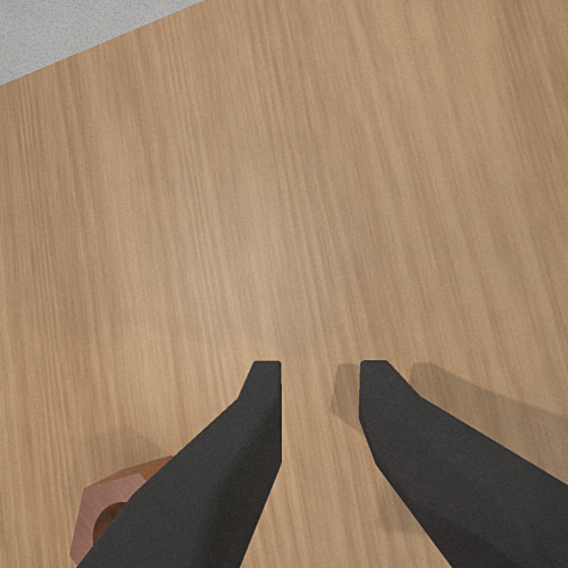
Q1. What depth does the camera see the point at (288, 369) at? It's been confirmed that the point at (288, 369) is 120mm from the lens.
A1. 120mm

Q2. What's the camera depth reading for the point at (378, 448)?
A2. 73mm

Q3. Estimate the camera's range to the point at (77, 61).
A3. 151mm

